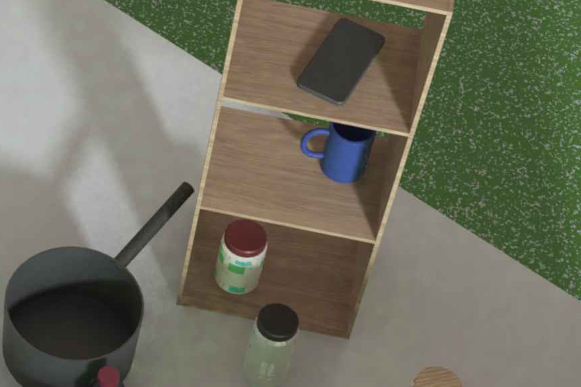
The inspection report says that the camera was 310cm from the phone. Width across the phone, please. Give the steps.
Distance ≈ 310.0 cm (as stated)
Edge pixels: (319, 47), (362, 76)
Apparent size = sqrt((362 - 319)^2 + (76 - 47)^2) = 52 px
Focal length ≈ 2120 px
Real size = distance * apparent size / focal length = 310.0 * 52 / 2120 = 7.6 cm
